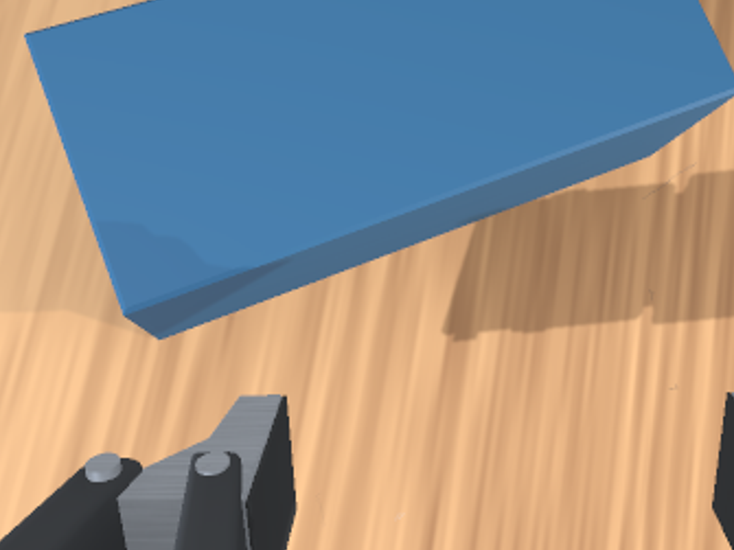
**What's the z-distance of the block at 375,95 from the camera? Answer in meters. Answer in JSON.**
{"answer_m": 0.163}

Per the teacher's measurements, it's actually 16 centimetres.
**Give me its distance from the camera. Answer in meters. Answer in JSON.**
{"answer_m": 0.16}

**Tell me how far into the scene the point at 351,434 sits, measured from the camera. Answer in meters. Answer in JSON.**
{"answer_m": 0.195}

